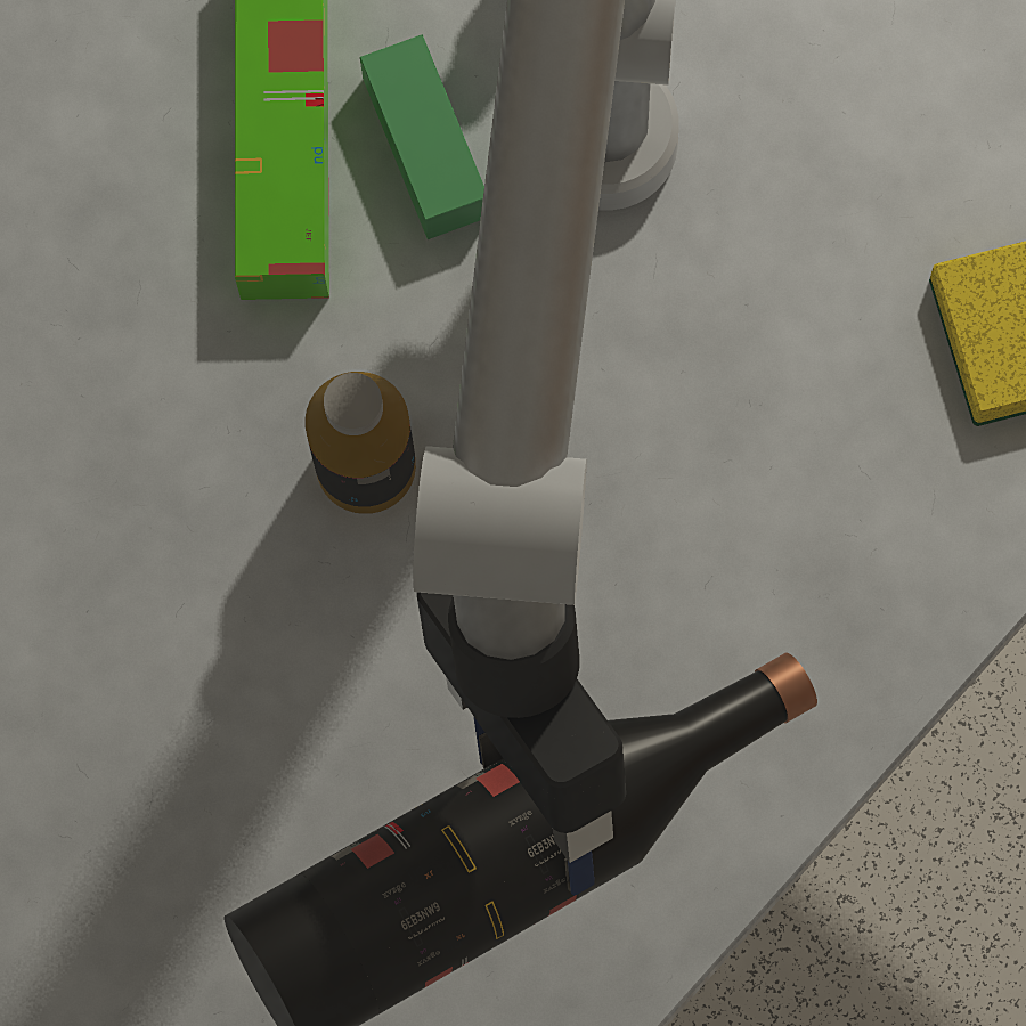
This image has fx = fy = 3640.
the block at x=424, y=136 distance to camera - 2 m.
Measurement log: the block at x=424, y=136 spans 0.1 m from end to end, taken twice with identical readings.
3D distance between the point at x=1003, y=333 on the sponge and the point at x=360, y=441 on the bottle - 0.3 m.
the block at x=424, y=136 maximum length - 0.1 m.
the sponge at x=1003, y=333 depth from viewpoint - 1.8 m.
